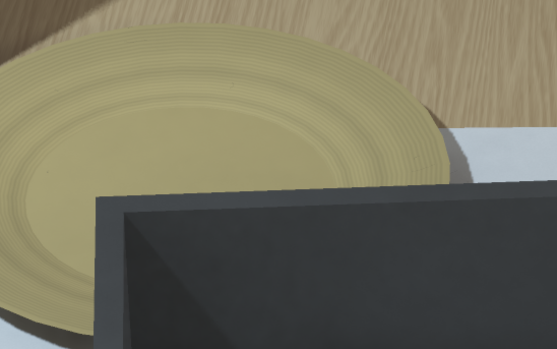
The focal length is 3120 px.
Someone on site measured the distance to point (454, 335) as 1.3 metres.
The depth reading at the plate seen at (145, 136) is 1.5 metres.
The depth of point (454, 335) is 1.3 metres.
